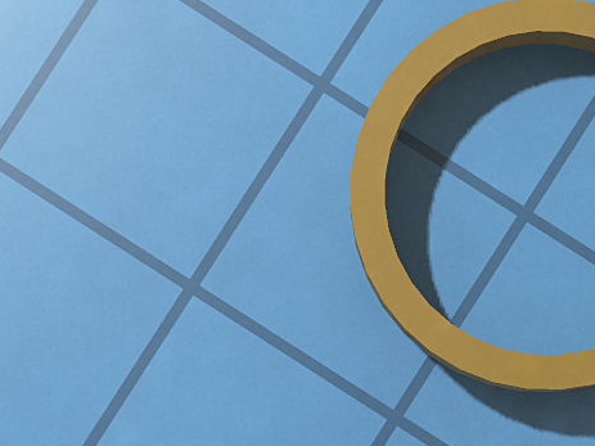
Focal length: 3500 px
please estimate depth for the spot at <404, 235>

84.1 centimeters.

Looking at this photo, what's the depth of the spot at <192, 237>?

84.2 centimeters.

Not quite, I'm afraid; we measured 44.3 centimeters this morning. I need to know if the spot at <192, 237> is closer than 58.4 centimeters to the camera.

Yes.

